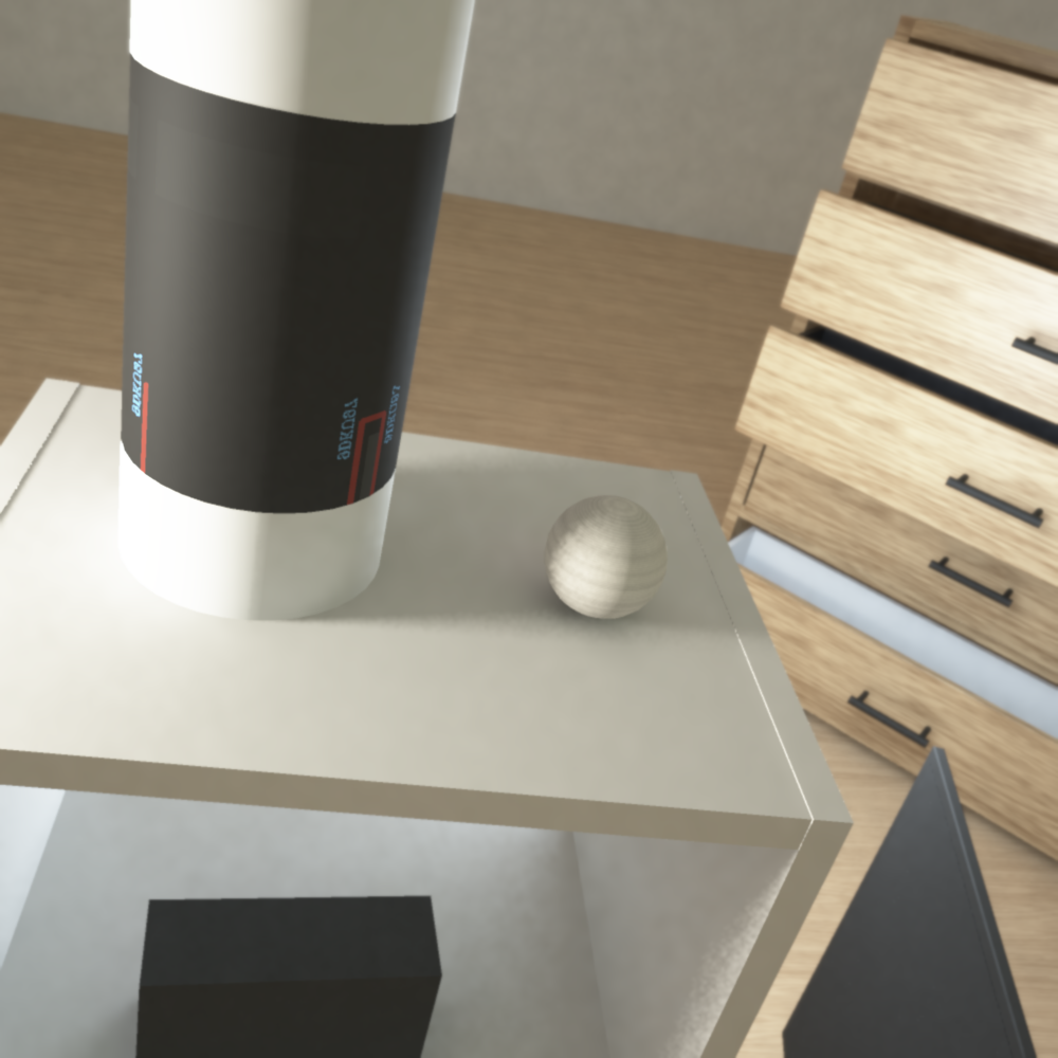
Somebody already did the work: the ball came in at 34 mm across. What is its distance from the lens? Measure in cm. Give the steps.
Actual span = 3.4 cm (your figure)
Opposite edges: (545, 557), (667, 557)
Span in pixels = 667 − 545 = 122 px
Focal length ≈ 1110 px
Distance = focal length × actual span / span in pixels = 1110 × 3.4 / 122 = 30.9 cm
